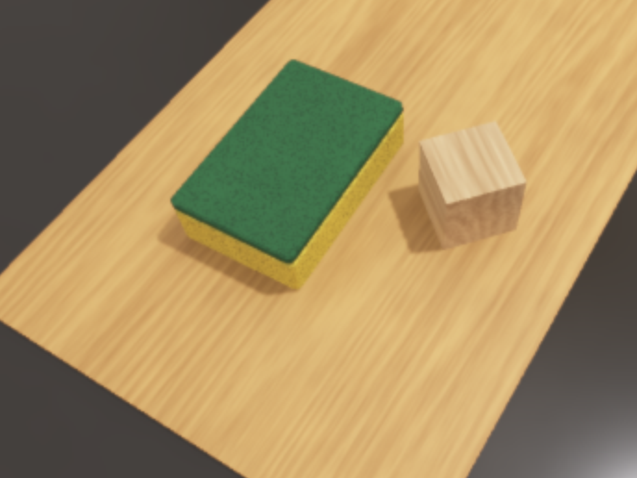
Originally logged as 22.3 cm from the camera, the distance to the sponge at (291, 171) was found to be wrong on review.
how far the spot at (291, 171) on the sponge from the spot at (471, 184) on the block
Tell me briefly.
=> Just about 8.4 cm.
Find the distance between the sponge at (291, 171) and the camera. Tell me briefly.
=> It's 34.3 cm away.
